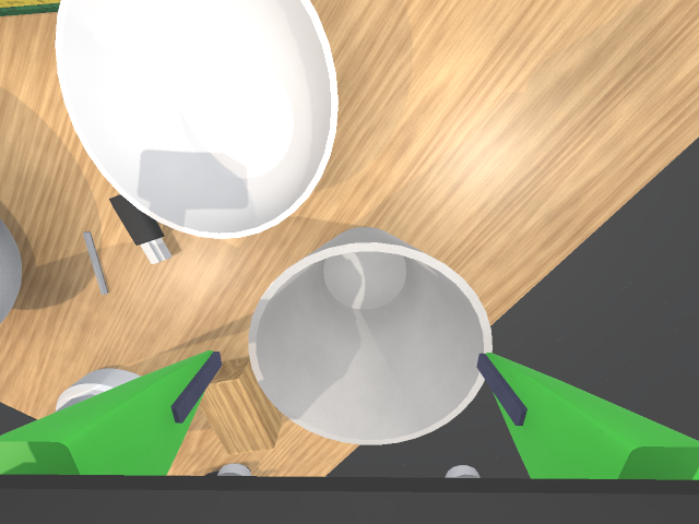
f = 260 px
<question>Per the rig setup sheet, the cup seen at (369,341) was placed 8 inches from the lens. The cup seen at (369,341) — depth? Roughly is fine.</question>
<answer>8 inches</answer>
